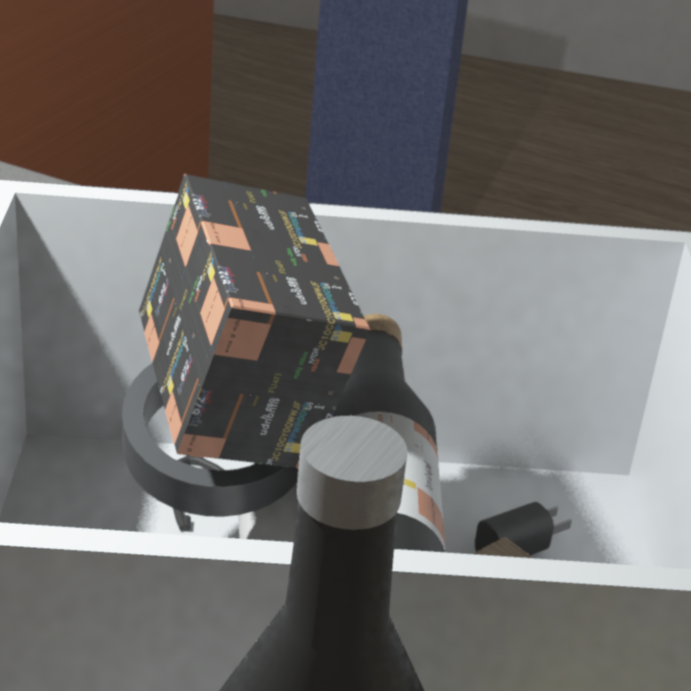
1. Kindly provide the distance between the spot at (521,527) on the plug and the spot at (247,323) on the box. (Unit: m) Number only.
0.25
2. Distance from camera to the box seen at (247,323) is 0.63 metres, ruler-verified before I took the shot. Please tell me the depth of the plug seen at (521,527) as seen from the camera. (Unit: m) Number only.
0.805
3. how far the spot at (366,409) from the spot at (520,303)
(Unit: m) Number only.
0.17
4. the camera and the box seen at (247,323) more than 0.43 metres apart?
yep
